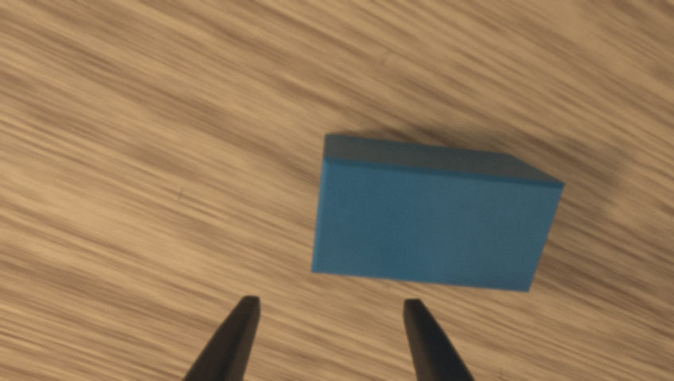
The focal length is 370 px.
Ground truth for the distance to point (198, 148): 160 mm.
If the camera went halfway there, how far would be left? That comes to 80 mm.
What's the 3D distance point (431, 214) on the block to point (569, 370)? It comes to 157 mm.
